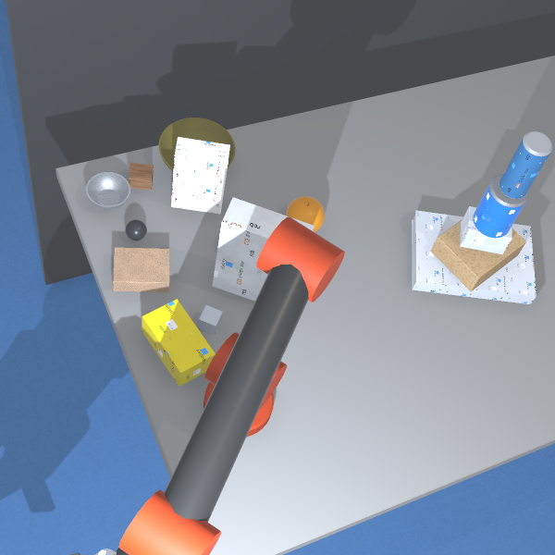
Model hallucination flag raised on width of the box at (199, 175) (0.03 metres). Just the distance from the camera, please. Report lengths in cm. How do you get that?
True span ~ 9.4 cm
Edge pixels: (174, 171), (225, 179)
Span in pixels = sqrt((225 - 174)**2 + (179 - 171)**2) = 52 px
Focal length ~ 990 px
Depth = focal length * true span / span in pixels = 990 * 9.4 / 52 = 179.0 cm
